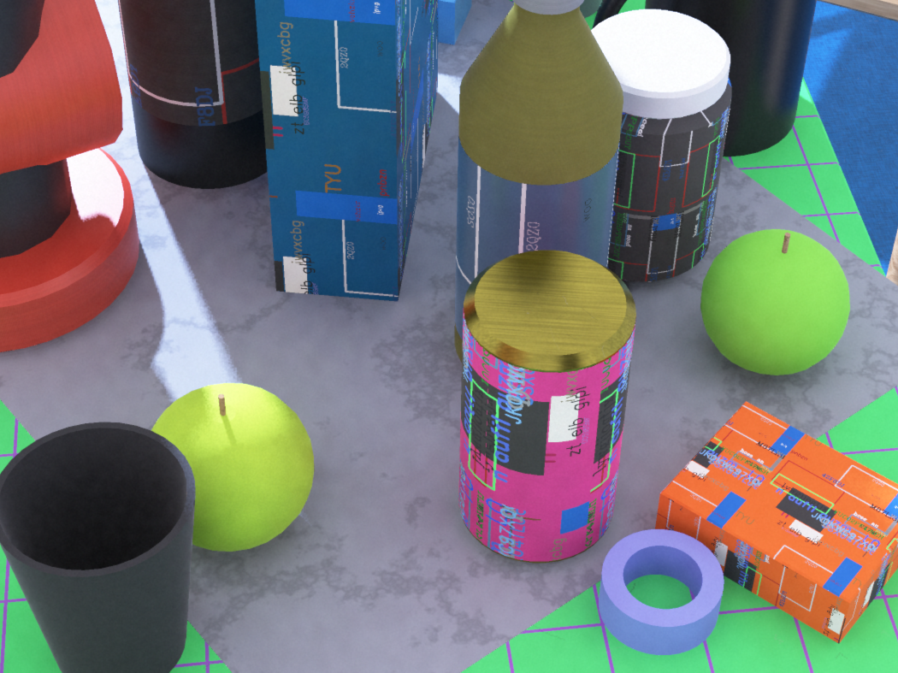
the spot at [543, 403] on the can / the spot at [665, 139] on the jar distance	17.9cm
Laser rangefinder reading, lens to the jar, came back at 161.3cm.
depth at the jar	161.3cm
